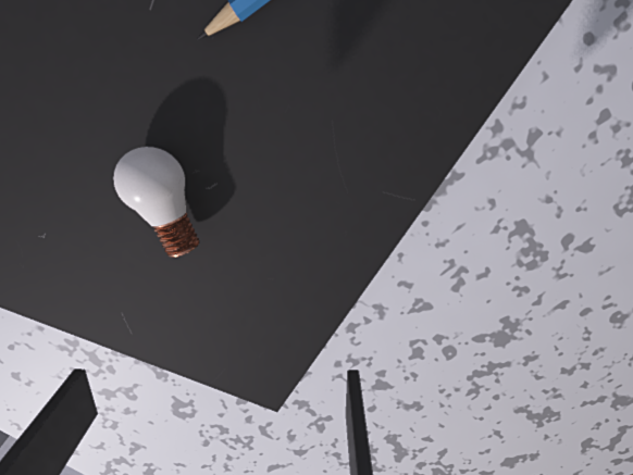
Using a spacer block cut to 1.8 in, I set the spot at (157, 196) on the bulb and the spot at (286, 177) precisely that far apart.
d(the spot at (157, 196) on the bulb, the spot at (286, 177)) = 1.8 in.
